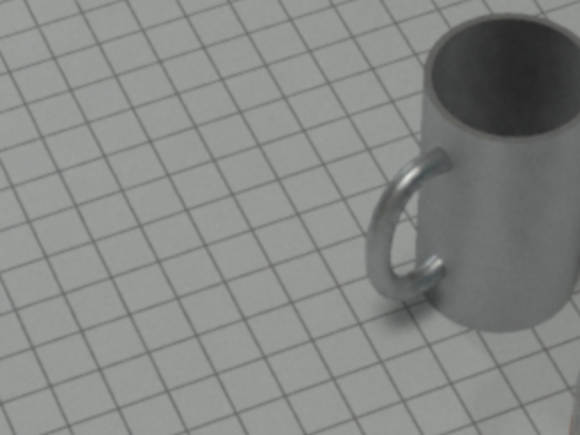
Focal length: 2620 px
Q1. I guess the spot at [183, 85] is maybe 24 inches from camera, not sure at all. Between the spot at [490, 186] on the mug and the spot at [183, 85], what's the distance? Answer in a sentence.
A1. The direct distance between the spot at [490, 186] on the mug and the spot at [183, 85] works out to 7.9 inches.

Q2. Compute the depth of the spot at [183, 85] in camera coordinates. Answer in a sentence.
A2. The camera sees the spot at [183, 85] at a depth of 44.4 inches.

